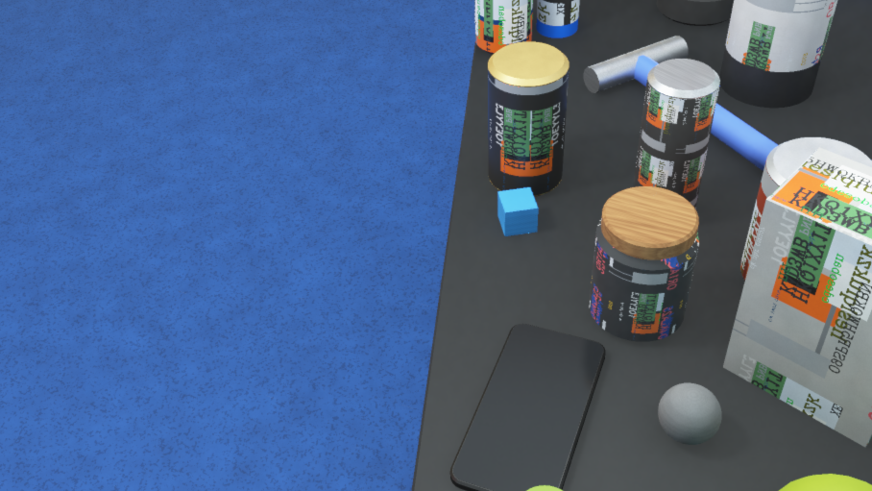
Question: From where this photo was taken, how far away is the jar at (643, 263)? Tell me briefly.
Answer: 61.7cm.

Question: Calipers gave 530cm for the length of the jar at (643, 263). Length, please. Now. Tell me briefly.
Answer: 530cm can't be right. It looks like about 11.2cm.

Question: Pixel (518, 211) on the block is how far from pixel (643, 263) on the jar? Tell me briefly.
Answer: Just about 15.4cm.

